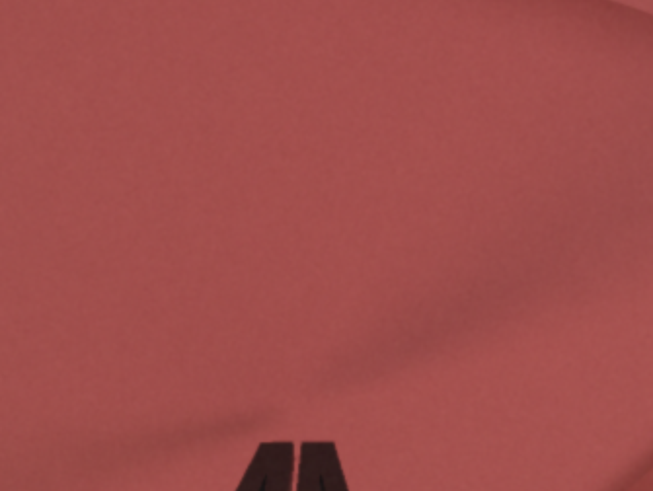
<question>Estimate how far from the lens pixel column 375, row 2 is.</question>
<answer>The distance between the lens and pixel column 375, row 2 is 65 millimetres.</answer>
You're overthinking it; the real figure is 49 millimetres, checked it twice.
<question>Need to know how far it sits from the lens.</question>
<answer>The distance from the camera to pixel column 375, row 2 is 49 millimetres.</answer>
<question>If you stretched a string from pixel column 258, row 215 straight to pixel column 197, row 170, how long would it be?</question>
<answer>The straight-line distance between pixel column 258, row 215 and pixel column 197, row 170 is 7 millimetres.</answer>
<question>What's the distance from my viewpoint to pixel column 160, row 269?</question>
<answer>The distance from the camera to pixel column 160, row 269 is 65 millimetres.</answer>
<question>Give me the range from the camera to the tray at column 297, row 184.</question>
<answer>The tray at column 297, row 184 is at a depth of 61 millimetres.</answer>
